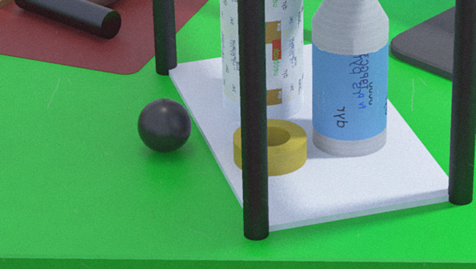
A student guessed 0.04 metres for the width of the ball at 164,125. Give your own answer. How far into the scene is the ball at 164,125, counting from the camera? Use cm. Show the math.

True span ≈ 4.2 cm
Endpoints: (145, 106), (183, 144)
Span in pixels = √((183 − 145)² + (144 − 106)²) = 54 px
Focal length ≈ 1770 px
Distance from the camera = focal length × true span / span in pixels = 1770 × 4.2 / 54 = 137.7 cm
